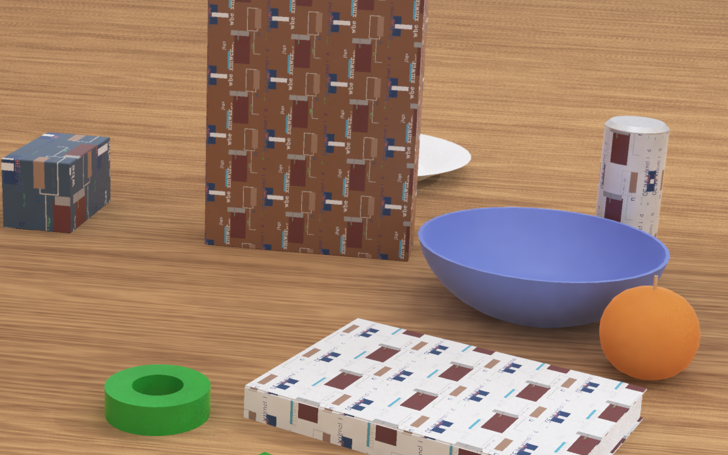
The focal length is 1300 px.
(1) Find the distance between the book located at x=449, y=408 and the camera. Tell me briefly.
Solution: Roughly 790 millimetres from the viewpoint.
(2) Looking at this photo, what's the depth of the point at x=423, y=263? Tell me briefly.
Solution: I'd say 1124 millimetres.
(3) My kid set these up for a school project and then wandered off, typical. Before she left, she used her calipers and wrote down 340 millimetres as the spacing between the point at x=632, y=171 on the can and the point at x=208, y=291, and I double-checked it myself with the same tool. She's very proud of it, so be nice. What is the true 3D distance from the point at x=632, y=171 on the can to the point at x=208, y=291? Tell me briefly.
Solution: It comes to 340 millimetres.
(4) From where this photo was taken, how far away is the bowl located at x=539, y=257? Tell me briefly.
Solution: The camera is 1032 millimetres from the bowl located at x=539, y=257.
